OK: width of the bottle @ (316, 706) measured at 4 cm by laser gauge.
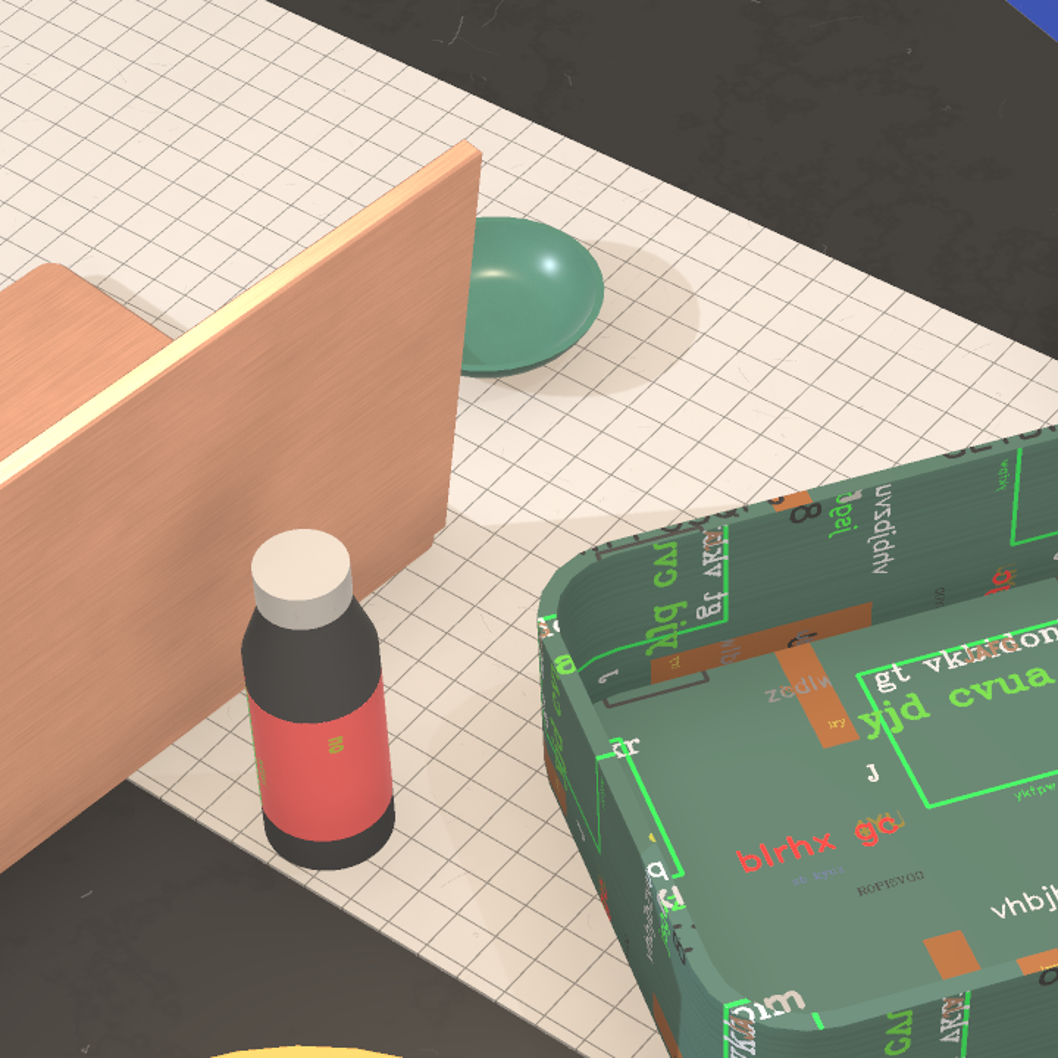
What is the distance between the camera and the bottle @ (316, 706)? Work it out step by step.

Actual size ≈ 4.0 cm (as stated)
Edge pixels: (248, 707), (383, 692)
Size in pixels = √((383 - 248)² + (707 - 692)²) = 136 px
Focal length ≈ 3800 px
Depth = focal length · actual size / size in pixels = 3800 · 4.0 / 136 = 111.8 cm
